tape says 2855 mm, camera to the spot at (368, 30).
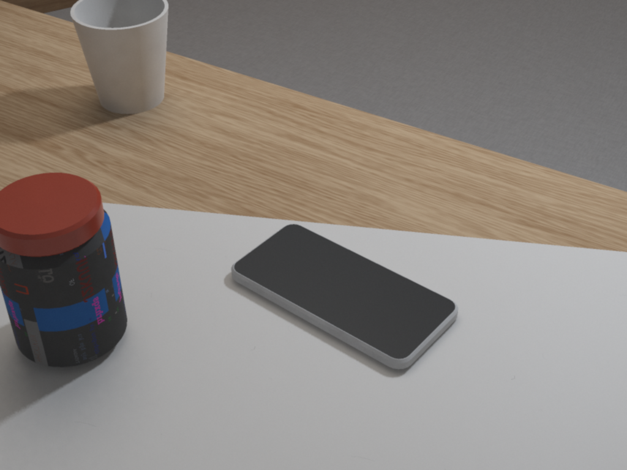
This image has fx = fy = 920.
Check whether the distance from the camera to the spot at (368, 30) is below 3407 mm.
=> yes
